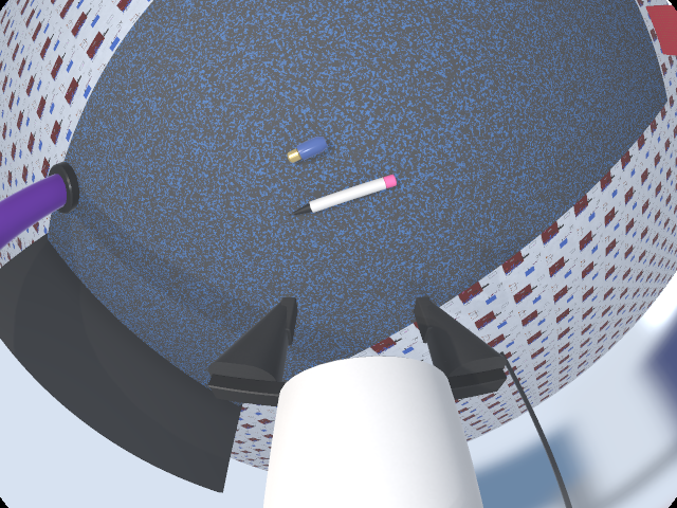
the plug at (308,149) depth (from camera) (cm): 24.8
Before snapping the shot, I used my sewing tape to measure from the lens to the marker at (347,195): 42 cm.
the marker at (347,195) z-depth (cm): 42
